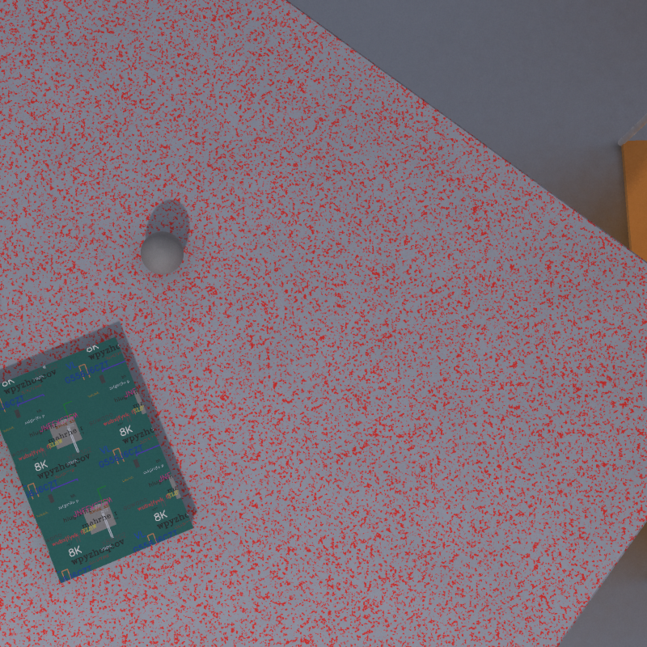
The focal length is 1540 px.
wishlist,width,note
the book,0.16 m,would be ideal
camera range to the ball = 1.5 m
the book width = 0.14 m
